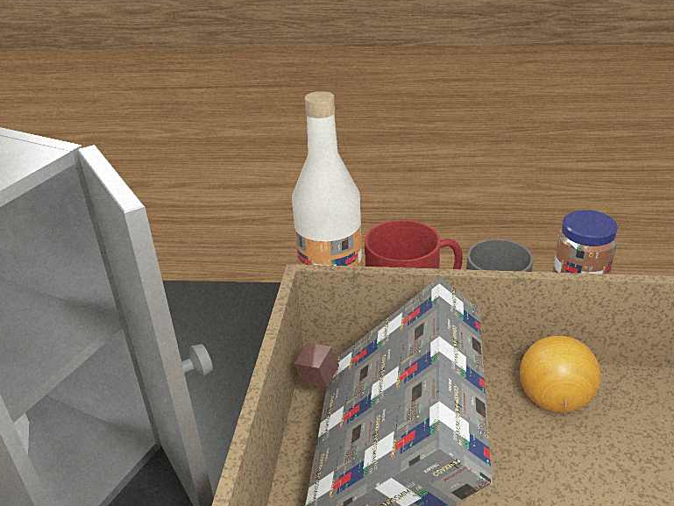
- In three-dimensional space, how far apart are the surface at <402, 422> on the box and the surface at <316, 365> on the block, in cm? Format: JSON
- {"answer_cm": 15.7}
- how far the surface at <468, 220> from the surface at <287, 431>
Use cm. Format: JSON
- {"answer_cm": 183.2}
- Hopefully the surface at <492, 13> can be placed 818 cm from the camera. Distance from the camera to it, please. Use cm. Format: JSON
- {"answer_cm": 391.5}
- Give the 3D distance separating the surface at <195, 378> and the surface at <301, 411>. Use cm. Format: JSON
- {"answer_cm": 13.9}
